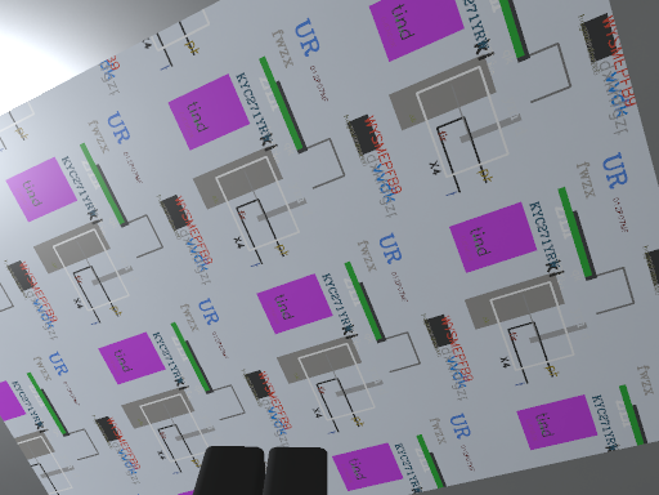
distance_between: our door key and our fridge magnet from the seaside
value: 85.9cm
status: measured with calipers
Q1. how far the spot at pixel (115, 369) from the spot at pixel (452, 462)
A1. 15.2cm.

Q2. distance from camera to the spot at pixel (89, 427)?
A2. 24.1cm.

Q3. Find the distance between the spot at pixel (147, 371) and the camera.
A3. 22.6cm.

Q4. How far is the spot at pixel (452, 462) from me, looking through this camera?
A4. 21.4cm.

